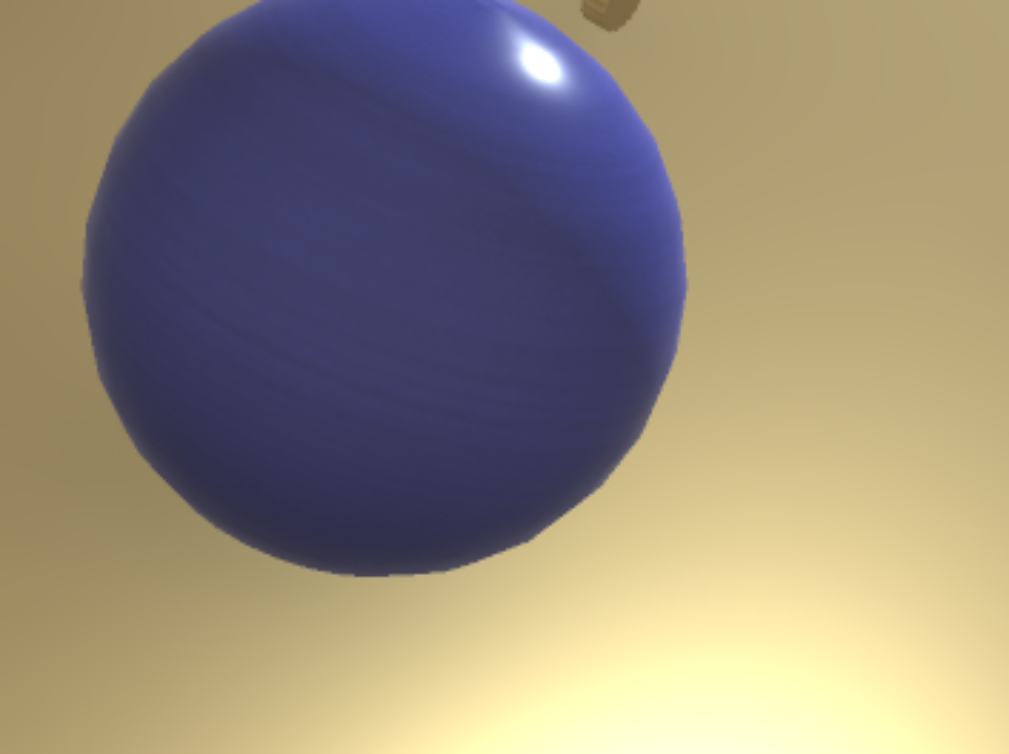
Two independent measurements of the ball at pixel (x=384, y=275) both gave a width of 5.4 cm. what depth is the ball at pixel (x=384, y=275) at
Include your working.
Actual size ≈ 5.4 cm (your figure)
Edge pixels: (172, 486), (597, 62)
Apparent size = sqrt((597 - 172)^2 + (486 - 62)^2) = 600 px
Focal length ≈ 2750 px
Depth = focal length * actual size / apparent size = 2750 * 5.4 / 600 = 24.8 cm
